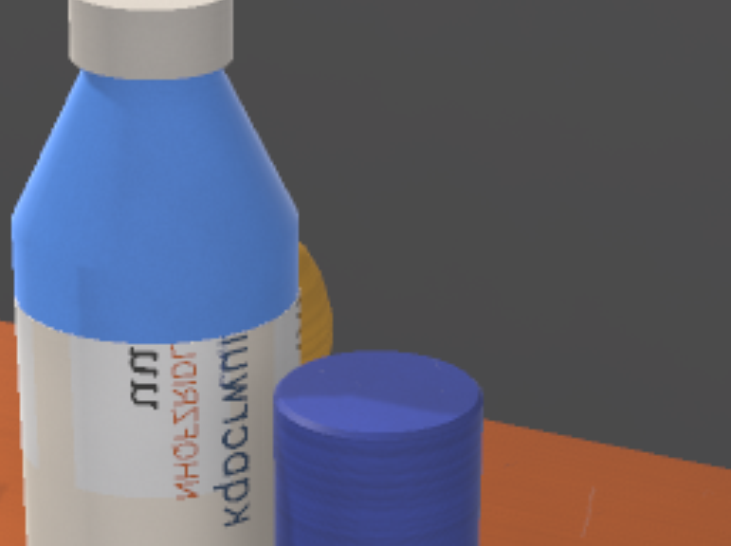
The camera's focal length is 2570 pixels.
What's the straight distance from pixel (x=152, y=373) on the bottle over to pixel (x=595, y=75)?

About 43 cm.

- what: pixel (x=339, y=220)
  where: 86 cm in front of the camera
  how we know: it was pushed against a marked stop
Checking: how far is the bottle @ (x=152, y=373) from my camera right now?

About 43.5 cm.

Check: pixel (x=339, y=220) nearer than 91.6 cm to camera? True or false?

True.

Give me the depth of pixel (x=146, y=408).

About 43.7 cm.

